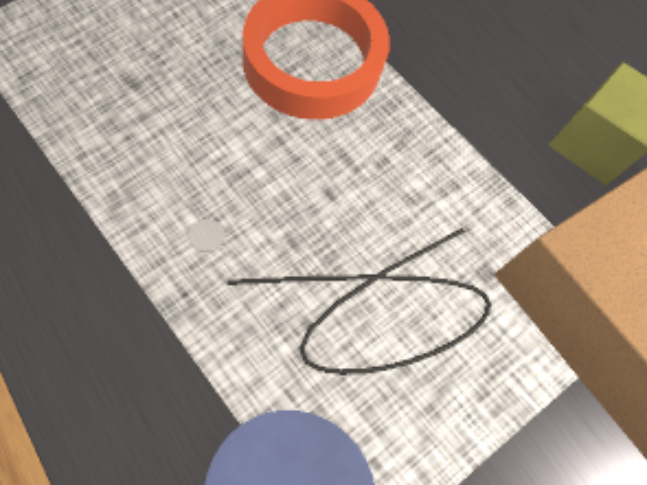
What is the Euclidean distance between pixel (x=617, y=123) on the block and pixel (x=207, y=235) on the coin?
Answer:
26 cm
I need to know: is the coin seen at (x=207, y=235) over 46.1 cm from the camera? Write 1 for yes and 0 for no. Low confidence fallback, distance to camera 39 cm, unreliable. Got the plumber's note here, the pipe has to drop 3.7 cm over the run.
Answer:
0
